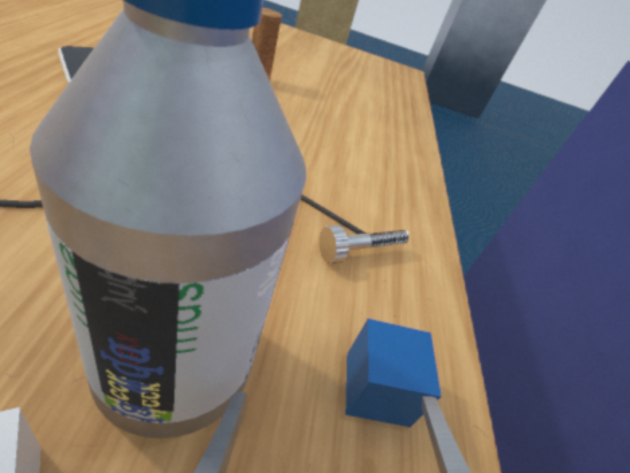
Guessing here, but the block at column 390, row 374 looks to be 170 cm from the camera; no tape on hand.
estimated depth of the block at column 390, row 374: 16.8 cm
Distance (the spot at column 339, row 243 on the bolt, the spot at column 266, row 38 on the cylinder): 25.5 cm
